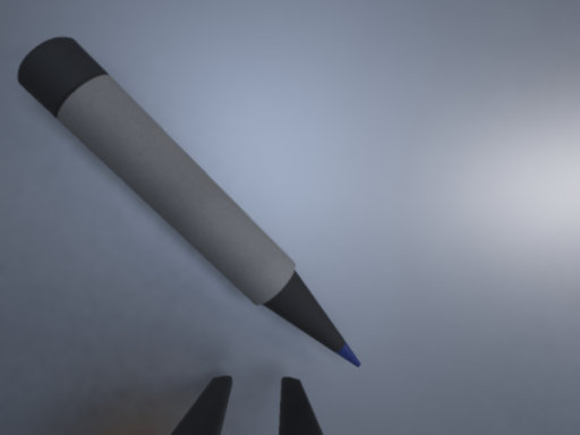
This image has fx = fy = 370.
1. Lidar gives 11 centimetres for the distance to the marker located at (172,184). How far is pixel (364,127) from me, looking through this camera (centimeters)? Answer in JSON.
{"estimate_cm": 15}
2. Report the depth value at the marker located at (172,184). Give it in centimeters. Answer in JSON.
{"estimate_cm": 11}
